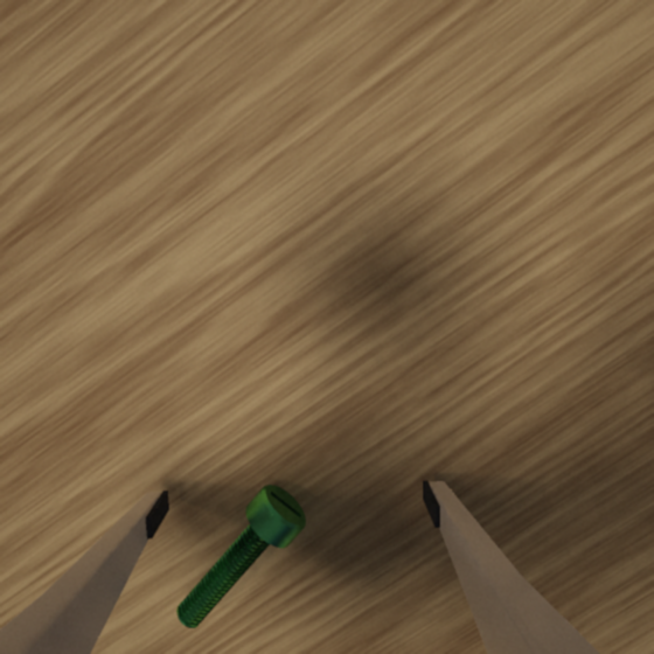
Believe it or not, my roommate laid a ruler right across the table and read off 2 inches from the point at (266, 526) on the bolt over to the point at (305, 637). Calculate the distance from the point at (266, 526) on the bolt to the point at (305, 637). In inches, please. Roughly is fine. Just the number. 2
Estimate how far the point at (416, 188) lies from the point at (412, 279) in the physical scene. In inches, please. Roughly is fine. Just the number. 1
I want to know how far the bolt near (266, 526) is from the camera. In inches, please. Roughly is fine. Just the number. 5
